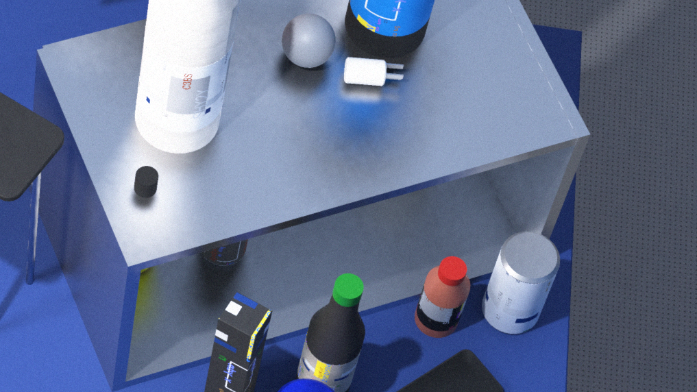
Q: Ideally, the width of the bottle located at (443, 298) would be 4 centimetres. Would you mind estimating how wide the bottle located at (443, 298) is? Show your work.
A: Depth ≈ 290.2 cm
Opposite edges: (422, 289), (465, 303)
Size in pixels = √((465 - 422)² + (303 - 289)²) = 45 px
Focal length ≈ 2650 px
Actual size = depth × size in pixels / focal length = 290.2 × 45 / 2650 = 4.9 cm
